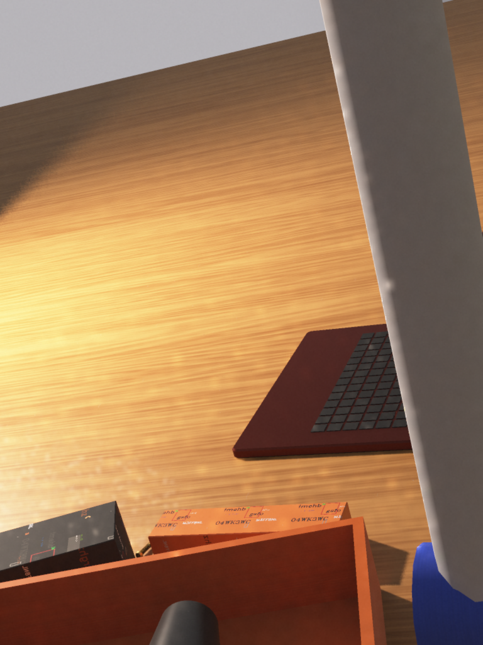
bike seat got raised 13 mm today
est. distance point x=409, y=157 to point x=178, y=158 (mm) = 2527
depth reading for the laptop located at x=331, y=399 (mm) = 1233
